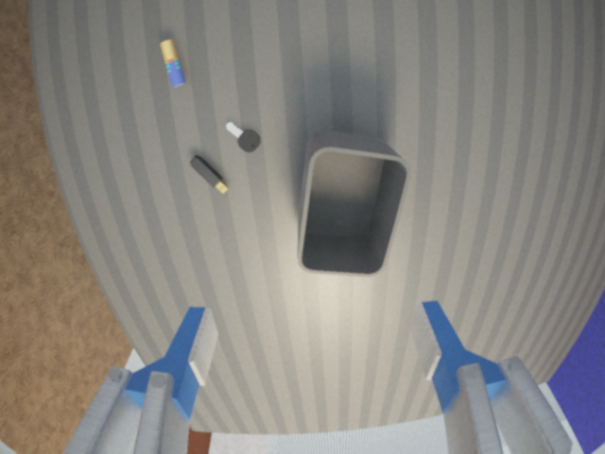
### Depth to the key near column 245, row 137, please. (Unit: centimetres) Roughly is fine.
31 centimetres.

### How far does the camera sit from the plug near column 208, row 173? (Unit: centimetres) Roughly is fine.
32 centimetres.

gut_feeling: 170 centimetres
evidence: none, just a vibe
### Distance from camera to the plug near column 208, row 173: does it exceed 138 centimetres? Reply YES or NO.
NO.

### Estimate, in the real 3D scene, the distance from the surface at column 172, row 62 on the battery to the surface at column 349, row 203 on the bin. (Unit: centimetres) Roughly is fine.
25 centimetres.

